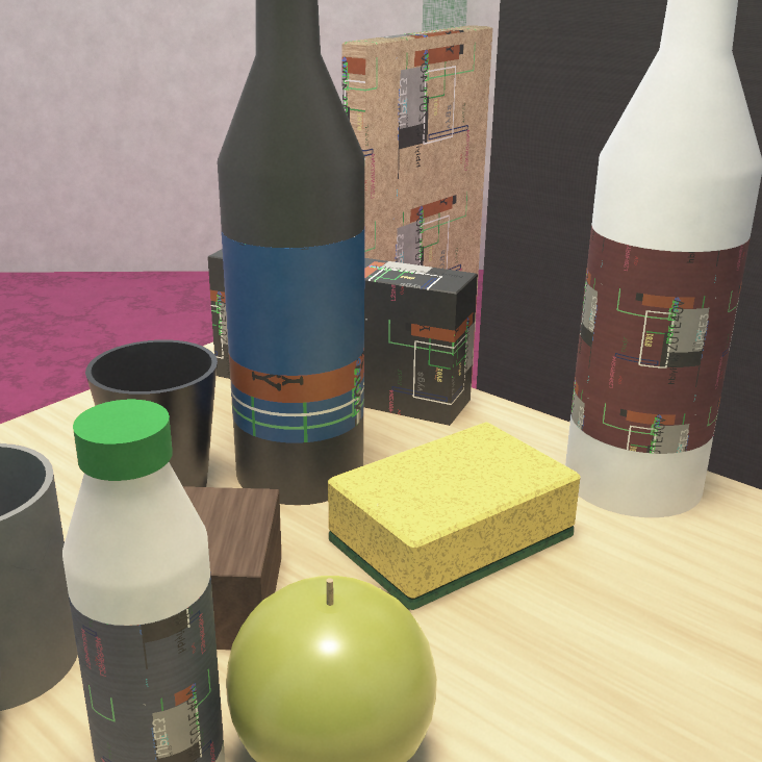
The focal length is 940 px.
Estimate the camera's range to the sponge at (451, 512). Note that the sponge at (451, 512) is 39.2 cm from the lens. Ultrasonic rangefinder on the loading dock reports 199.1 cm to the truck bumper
The depth is 39.2 cm.
